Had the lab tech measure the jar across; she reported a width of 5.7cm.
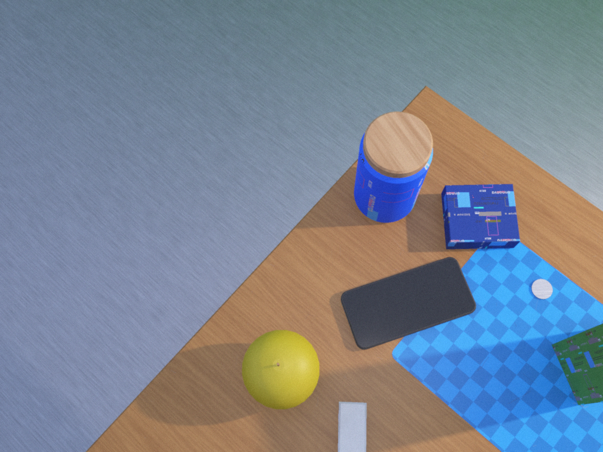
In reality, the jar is 5.7cm wide.
